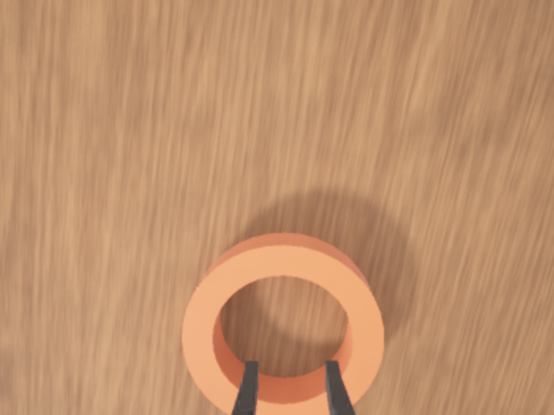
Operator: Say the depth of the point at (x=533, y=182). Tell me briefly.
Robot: Its depth is about 22.3 centimeters.
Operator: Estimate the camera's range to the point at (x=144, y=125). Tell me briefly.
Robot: Approximately 22.7 centimeters.
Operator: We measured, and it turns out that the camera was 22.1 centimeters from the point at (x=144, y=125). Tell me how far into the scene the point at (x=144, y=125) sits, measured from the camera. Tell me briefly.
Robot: The depth is 22.1 centimeters.
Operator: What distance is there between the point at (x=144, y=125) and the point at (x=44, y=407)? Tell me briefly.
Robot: I get 18.5 centimeters.
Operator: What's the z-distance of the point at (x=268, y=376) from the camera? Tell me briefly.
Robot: The camera is 24.9 centimeters from the point at (x=268, y=376).
